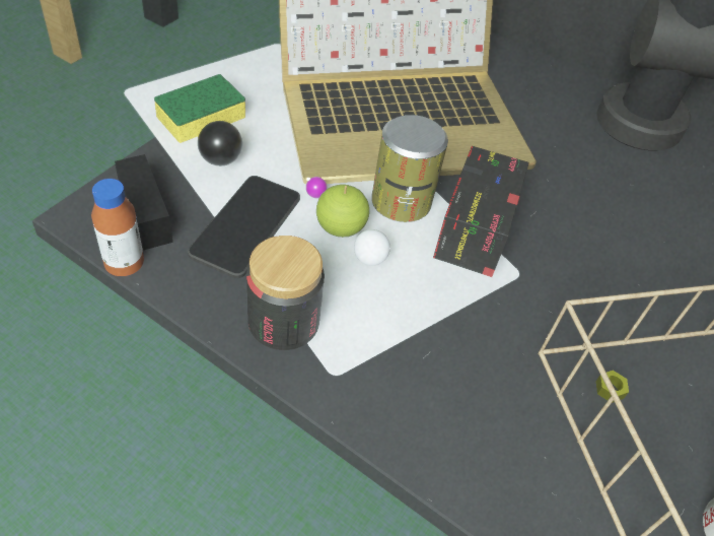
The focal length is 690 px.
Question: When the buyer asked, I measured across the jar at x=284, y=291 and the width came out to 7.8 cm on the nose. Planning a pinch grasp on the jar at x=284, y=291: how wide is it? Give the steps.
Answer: True size ≈ 7.8 cm (your figure)
Answer: 7.8 cm
